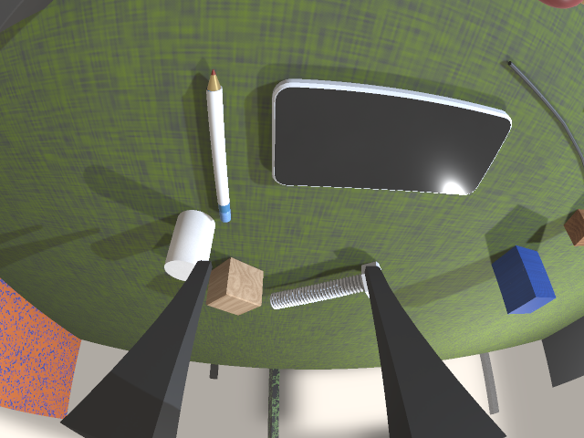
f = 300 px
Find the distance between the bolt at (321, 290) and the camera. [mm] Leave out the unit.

307

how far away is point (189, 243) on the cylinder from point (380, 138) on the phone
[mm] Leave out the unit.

153

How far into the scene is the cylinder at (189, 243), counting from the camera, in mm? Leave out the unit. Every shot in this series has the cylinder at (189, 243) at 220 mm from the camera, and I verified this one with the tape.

220

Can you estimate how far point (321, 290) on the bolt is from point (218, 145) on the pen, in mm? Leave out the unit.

201

